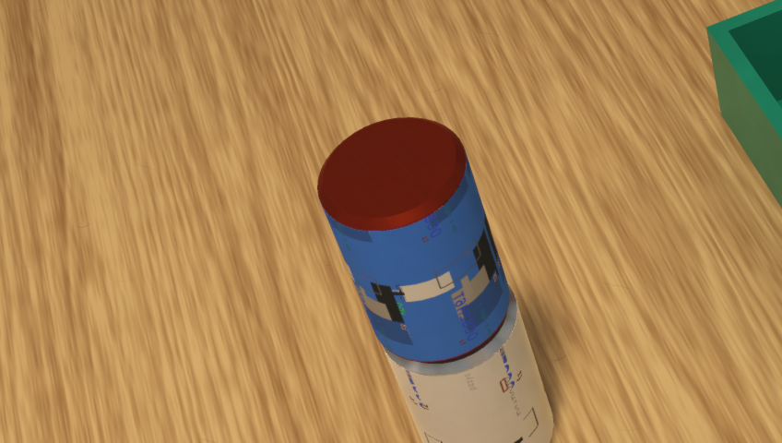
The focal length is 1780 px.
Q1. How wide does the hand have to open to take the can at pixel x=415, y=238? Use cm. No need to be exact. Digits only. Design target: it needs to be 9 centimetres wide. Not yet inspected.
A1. 7

